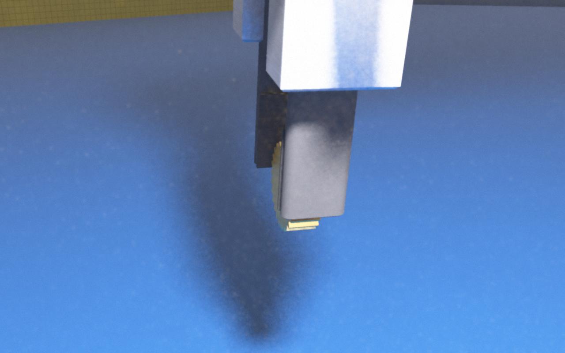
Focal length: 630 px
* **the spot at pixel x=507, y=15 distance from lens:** 258.2 cm.
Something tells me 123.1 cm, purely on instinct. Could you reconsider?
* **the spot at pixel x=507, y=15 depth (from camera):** 258.2 cm.
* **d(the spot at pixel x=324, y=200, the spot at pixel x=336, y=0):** 6.1 cm.
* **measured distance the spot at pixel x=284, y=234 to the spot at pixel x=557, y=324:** 19.3 cm.
